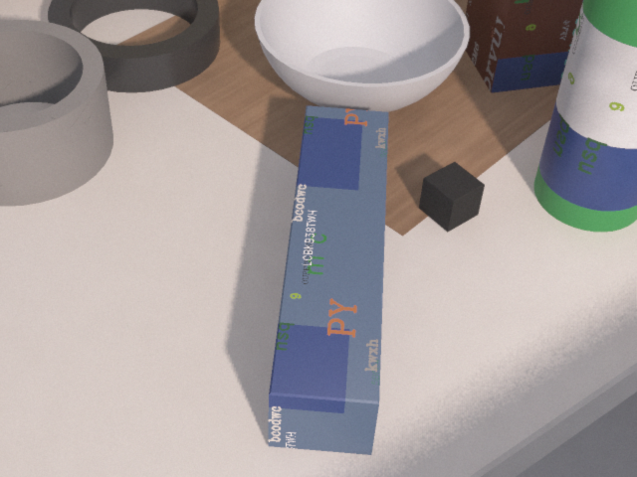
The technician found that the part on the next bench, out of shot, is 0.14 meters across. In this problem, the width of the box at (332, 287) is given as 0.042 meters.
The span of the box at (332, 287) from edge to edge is 0.042 meters.
